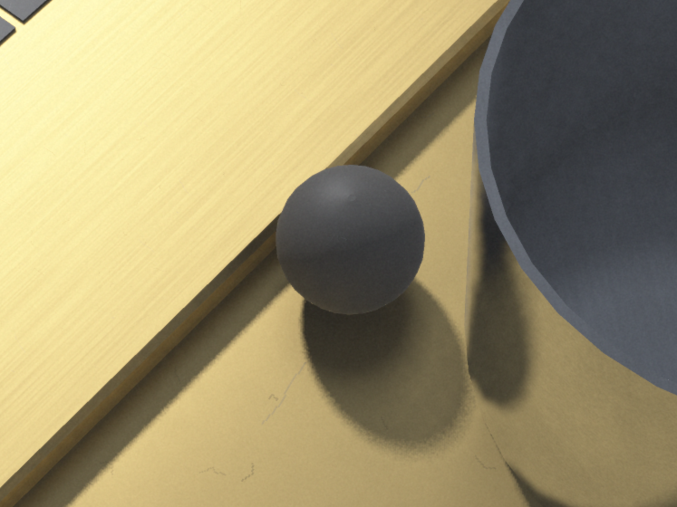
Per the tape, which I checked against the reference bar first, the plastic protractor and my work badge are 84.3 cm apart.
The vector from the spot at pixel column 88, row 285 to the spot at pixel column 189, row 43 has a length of 8.5 cm.
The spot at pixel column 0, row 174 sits 80.2 cm from the camera.
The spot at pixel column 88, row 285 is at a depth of 78.2 cm.
